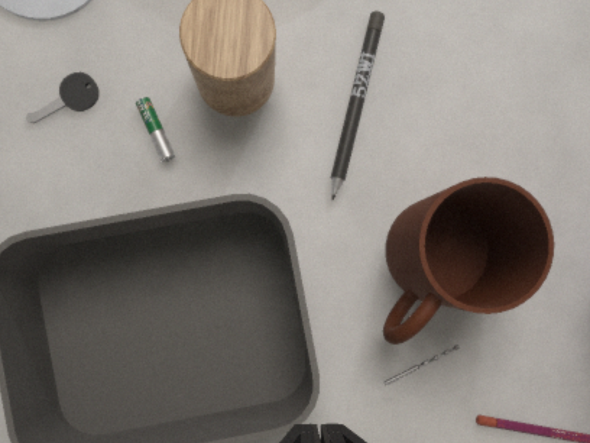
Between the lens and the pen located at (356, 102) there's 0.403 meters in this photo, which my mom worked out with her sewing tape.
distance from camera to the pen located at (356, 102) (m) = 0.403
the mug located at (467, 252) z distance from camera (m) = 0.404
